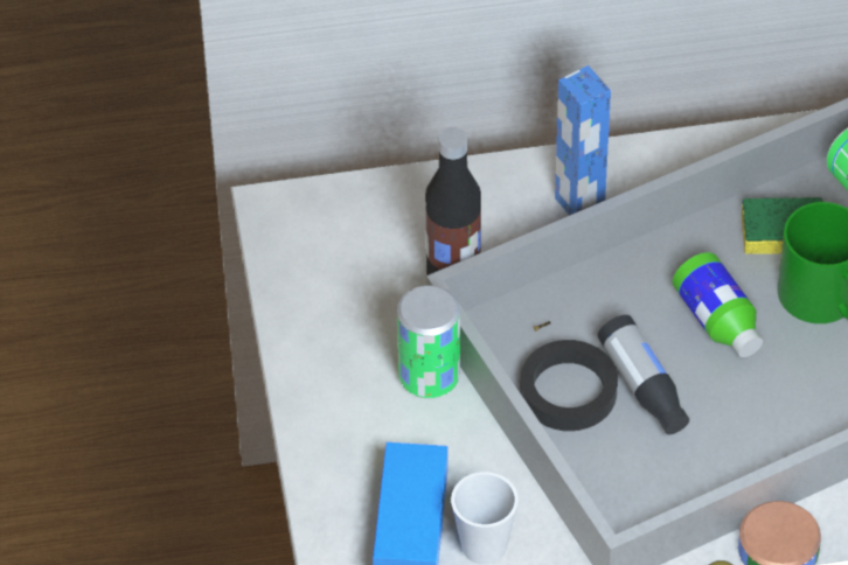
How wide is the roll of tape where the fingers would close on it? 0.1 metres
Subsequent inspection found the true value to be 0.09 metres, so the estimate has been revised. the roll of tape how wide 0.09 metres
